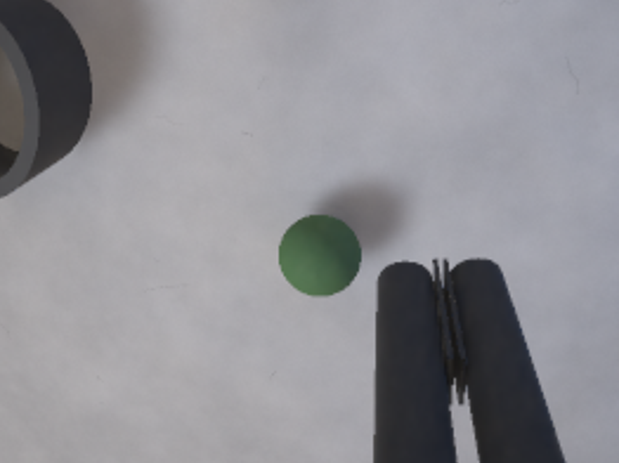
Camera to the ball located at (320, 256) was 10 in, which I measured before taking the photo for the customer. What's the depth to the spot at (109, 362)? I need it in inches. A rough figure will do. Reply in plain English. It's 14 in away.
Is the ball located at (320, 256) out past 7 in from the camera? yep
